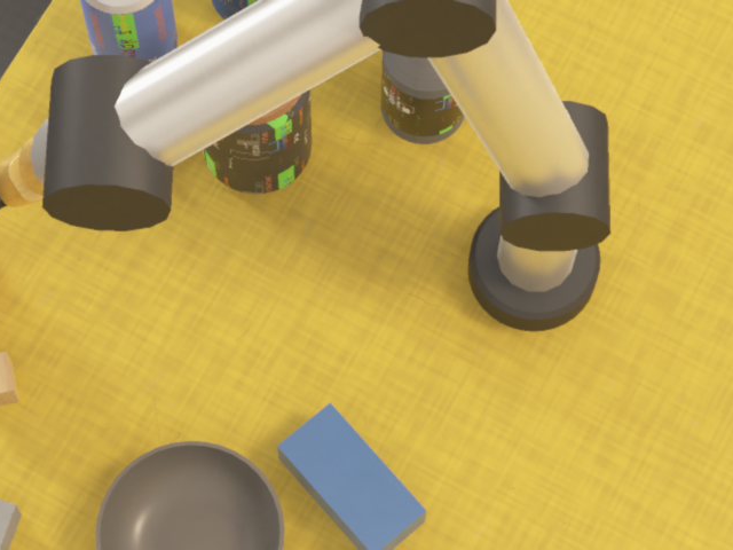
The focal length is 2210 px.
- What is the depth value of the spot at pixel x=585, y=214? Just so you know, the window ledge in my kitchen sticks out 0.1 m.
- around 1.42 m
